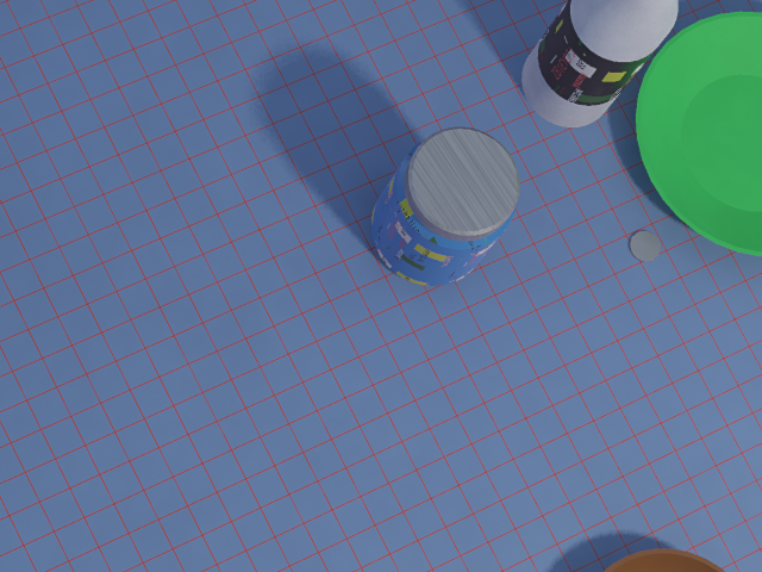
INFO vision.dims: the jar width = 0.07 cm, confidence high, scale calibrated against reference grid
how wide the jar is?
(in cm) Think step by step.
0.07 cm can't be right, so I'll go by the picture.
Distance ≈ 170.3 cm
Edge pixels: (396, 173), (496, 239)
Size in pixels = √((496 − 396)² + (239 − 173)²) = 120 px
Focal length ≈ 2900 px
Actual size = distance × size in pixels ÷ focal length = 170.3 × 120 ÷ 2900 = 7.0 cm
